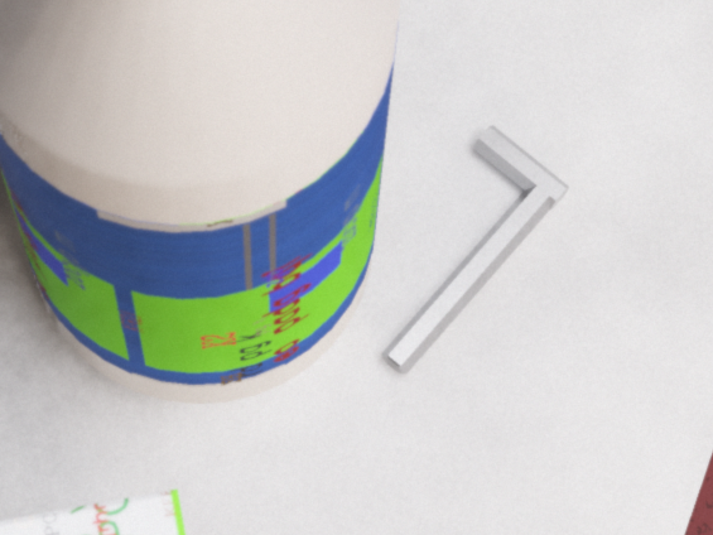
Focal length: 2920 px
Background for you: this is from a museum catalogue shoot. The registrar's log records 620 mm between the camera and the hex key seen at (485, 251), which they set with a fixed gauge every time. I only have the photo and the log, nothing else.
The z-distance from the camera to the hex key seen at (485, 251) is 620 mm.
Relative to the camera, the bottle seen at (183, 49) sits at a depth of 442 mm.
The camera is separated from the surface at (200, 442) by 614 mm.
